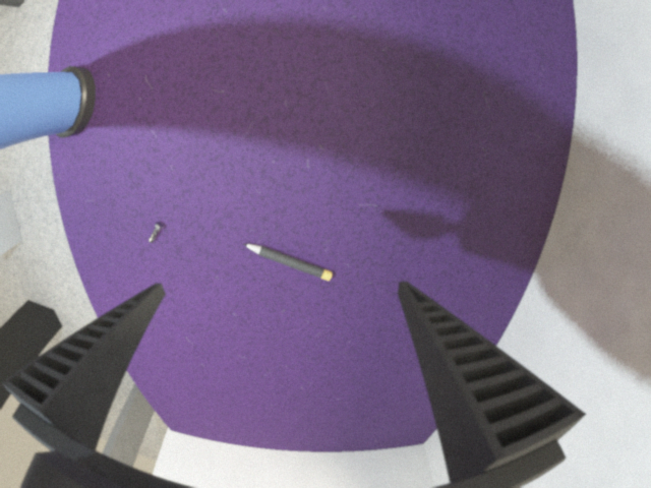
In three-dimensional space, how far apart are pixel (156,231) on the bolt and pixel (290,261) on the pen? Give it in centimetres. 16.2 cm
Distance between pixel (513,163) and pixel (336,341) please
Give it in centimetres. 31.9 cm
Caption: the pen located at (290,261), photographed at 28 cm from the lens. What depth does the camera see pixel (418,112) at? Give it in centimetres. 22.3 cm
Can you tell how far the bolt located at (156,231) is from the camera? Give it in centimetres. 26.3 cm
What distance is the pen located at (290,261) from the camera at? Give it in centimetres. 28 cm
